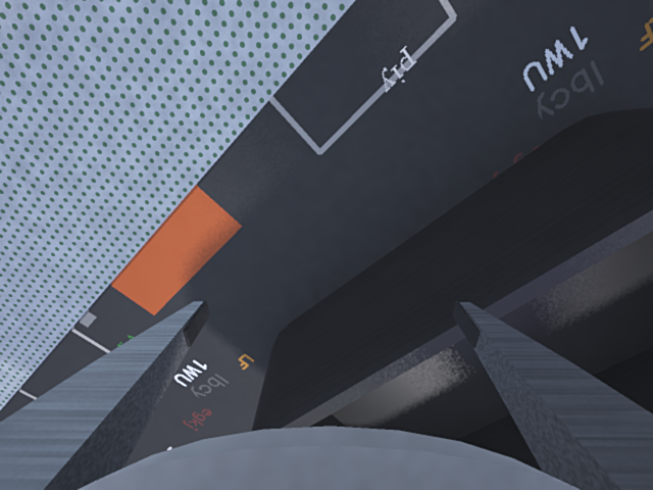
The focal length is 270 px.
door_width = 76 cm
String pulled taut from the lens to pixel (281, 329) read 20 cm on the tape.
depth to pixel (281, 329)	20 cm.
